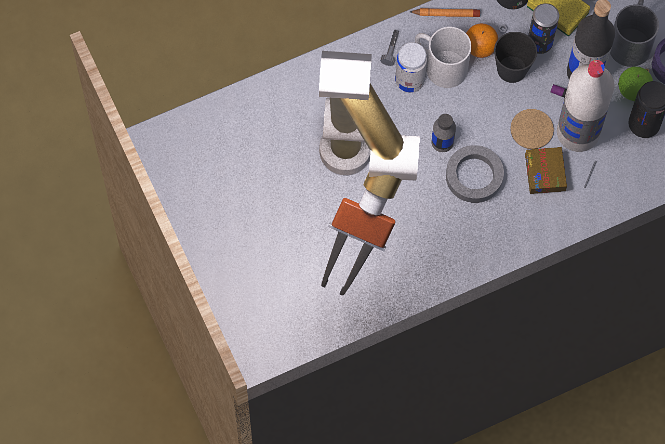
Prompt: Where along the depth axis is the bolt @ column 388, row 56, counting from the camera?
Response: 4.52 m.

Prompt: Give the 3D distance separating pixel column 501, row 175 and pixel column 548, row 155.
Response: 0.11 m.

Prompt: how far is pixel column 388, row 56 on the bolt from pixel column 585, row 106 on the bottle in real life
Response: 0.46 m.

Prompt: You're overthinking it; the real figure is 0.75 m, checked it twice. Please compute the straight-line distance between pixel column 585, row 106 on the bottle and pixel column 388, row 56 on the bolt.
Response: 0.75 m.

